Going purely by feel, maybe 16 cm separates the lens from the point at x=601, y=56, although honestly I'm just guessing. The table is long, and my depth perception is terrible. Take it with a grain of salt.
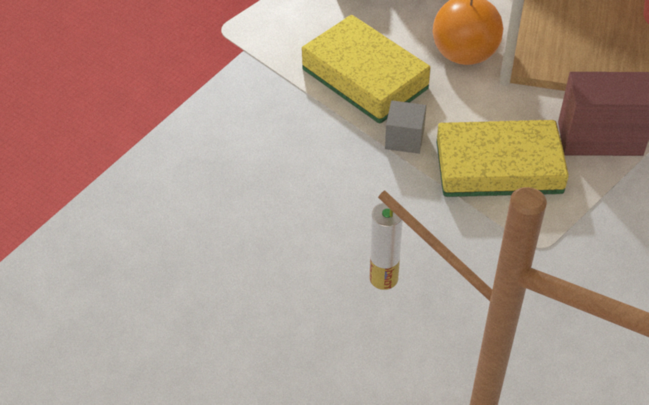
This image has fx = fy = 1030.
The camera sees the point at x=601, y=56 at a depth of 105 cm.
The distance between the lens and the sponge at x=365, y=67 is 101 cm.
